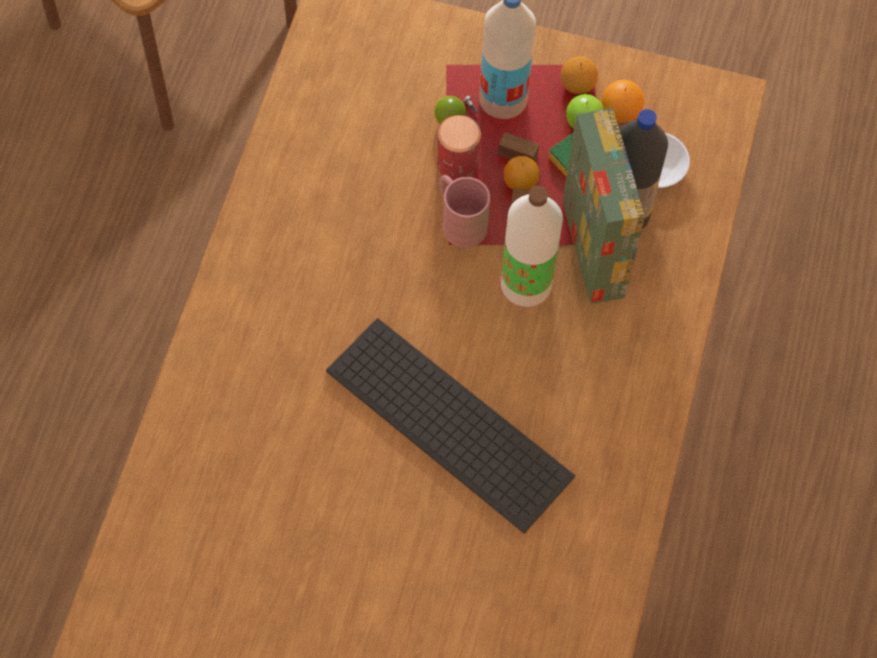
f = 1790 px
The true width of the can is 0.07m.
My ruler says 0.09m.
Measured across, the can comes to 0.09m.
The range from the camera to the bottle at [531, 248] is 3.66m.
